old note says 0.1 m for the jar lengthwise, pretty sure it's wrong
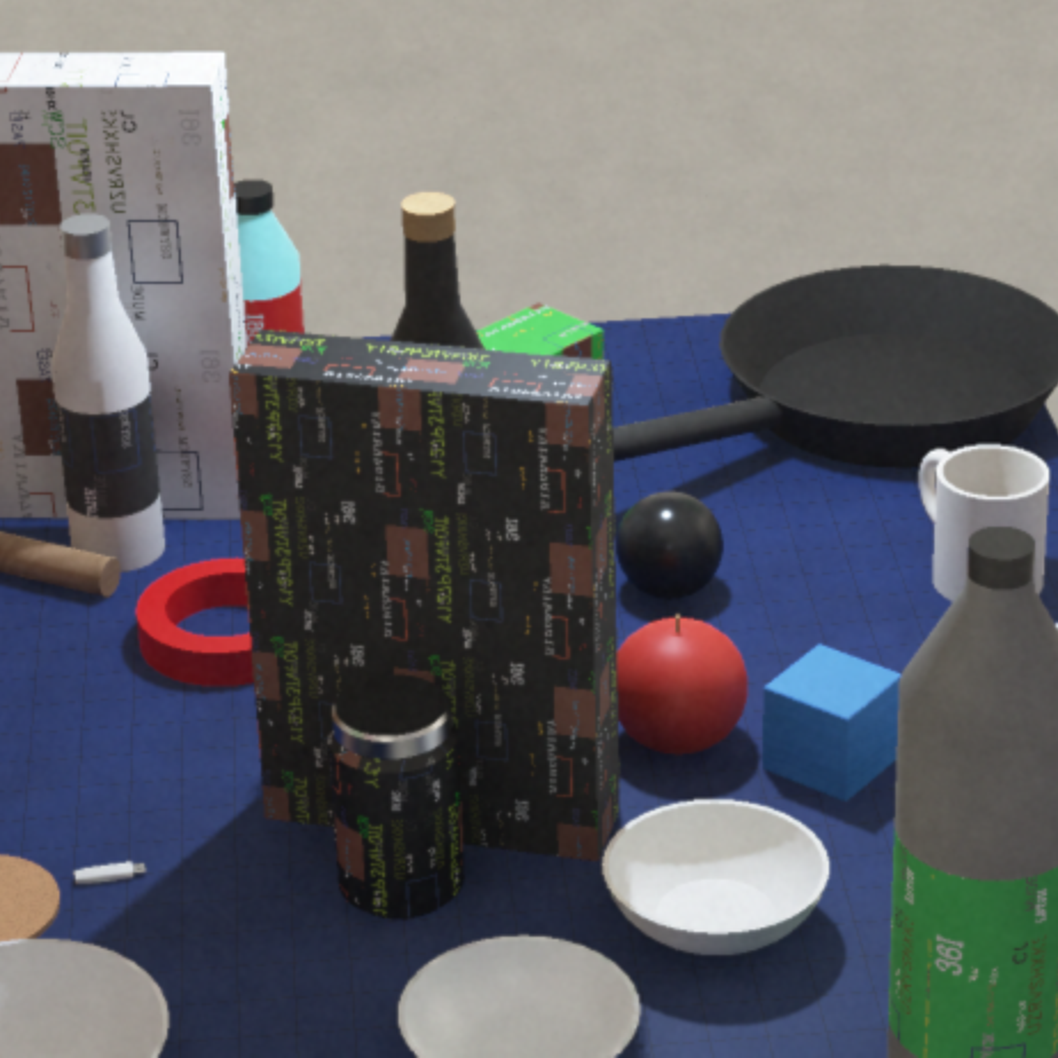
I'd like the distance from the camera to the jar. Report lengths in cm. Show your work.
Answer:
Physical size ≈ 13.1 cm
Edges: (388, 675), (404, 918)
Size in the image = √((404 - 388)² + (918 - 675)²) = 244 px
Focal length ≈ 3320 px
Depth = focal length × physical size / size in the image = 3320 × 13.1 / 244 = 178.2 cm
